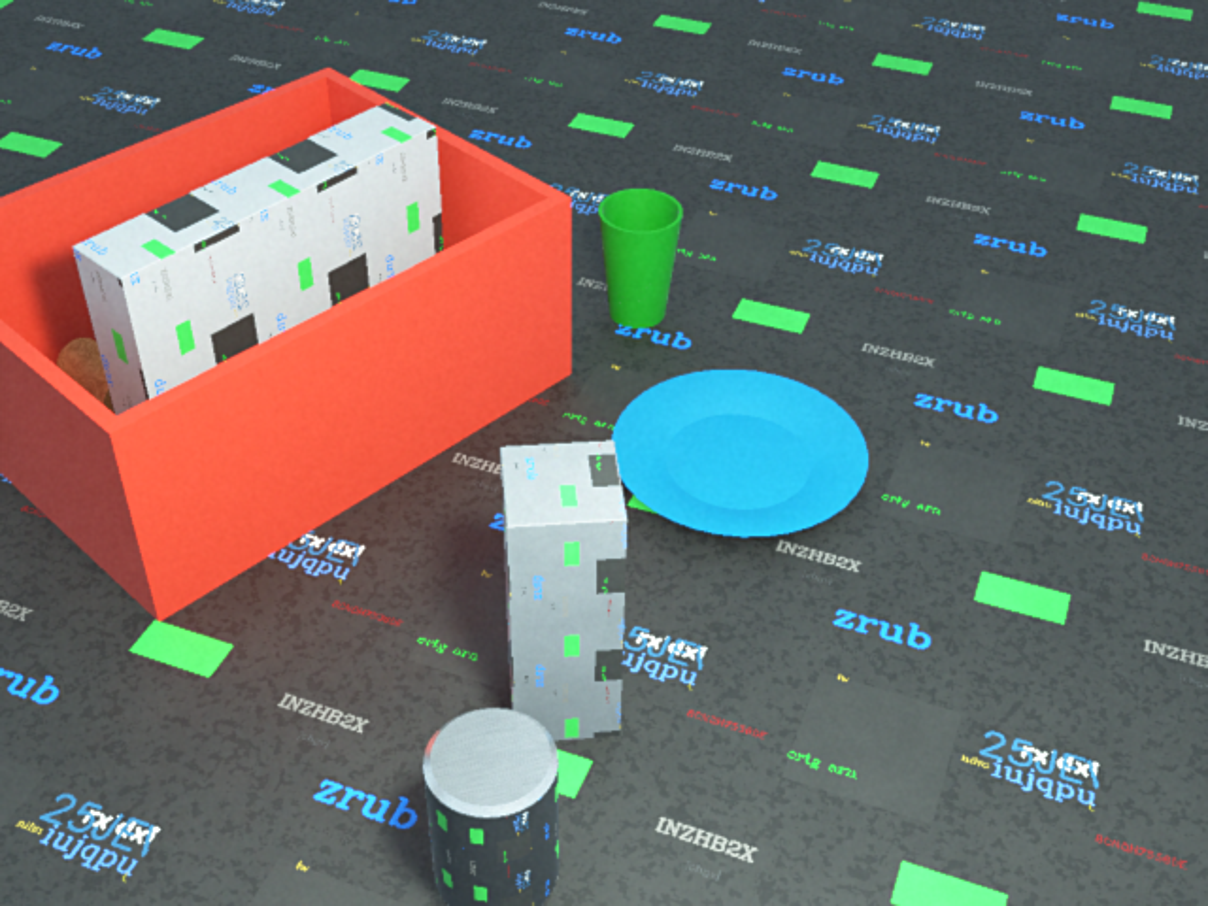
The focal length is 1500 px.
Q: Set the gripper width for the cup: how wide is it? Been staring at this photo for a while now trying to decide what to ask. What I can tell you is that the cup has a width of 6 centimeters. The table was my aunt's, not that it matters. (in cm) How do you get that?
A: True size = 6.0 cm (as stated)
There's nothing to calculate: the width is 6.0 cm.
